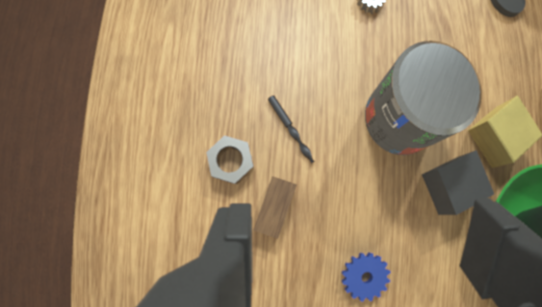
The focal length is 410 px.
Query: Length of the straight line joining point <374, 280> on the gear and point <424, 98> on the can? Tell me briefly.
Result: Approximately 174 mm.
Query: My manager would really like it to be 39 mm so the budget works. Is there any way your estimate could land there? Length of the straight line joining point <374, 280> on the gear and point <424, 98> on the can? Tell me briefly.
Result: Around 174 mm, point to point.
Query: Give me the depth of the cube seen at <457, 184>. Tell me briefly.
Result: Approximately 337 mm.
